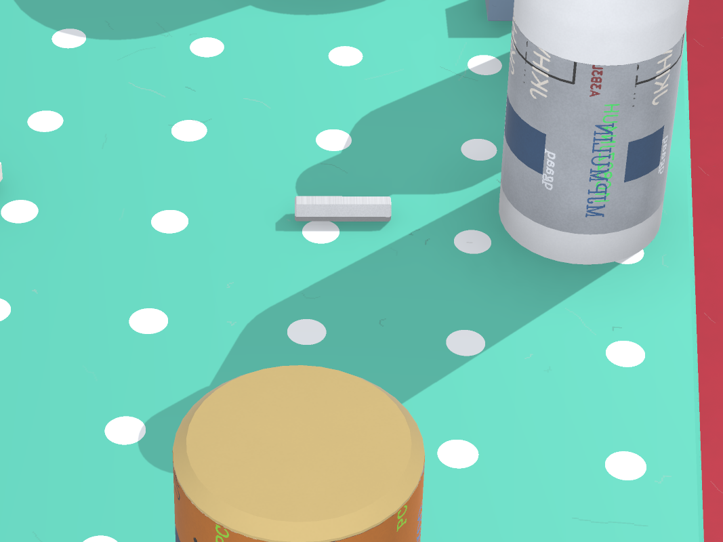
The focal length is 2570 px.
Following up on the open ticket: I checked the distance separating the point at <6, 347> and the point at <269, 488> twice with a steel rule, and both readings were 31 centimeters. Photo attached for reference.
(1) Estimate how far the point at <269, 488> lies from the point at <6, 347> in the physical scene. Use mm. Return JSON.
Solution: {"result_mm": 310}
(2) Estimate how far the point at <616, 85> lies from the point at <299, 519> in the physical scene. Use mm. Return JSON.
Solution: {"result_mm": 359}
